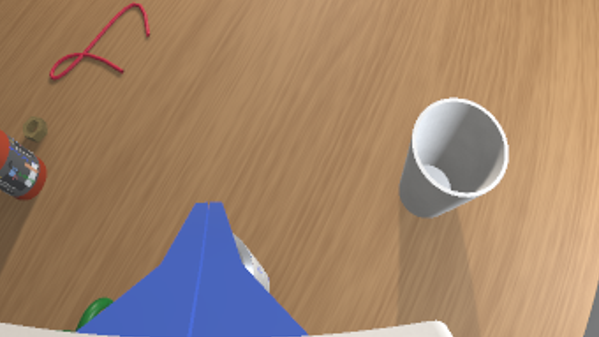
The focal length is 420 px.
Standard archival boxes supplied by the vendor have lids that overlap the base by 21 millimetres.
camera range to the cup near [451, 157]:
362 millimetres
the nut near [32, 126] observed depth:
412 millimetres
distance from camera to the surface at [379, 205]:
381 millimetres
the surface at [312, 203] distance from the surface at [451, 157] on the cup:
132 millimetres
